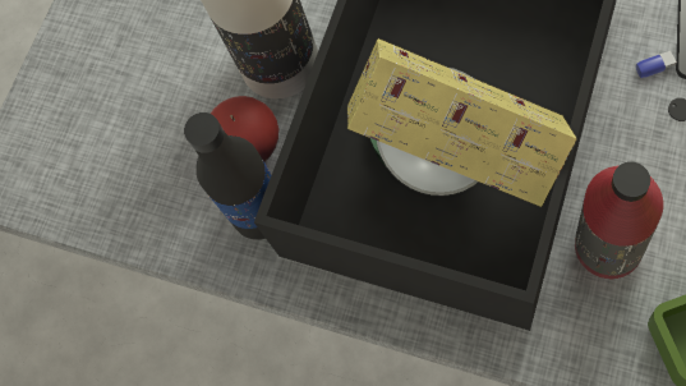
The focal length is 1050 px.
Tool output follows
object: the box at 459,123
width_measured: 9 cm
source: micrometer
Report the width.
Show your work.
Physical size ≈ 9.0 cm, as given
No estimate is needed, so the answer is 9.0 cm.
